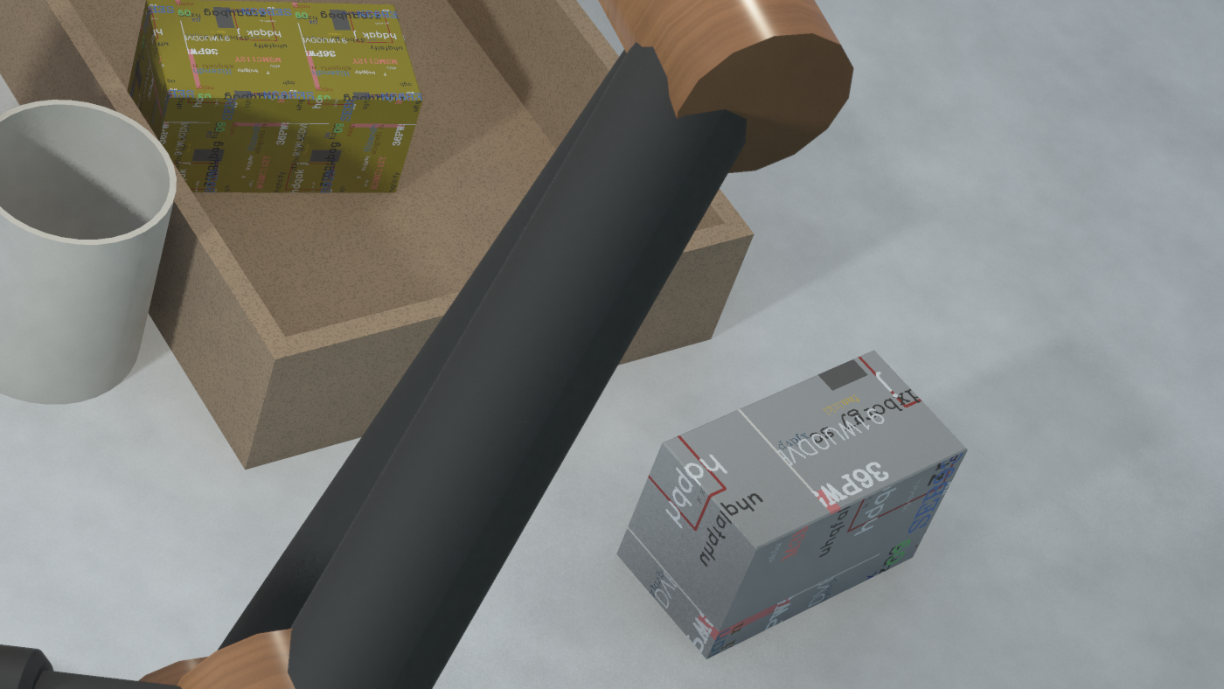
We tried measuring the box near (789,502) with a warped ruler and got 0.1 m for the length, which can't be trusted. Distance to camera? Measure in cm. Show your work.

Actual span ≈ 15.7 cm
Endpoints: (635, 575), (943, 423)
Span in pixels = √((943 − 635)² + (575 − 423)²) = 343 px
Focal length ≈ 3260 px
Distance from the camera = focal length × actual span / span in pixels = 3260 × 15.7 / 343 = 149.2 cm
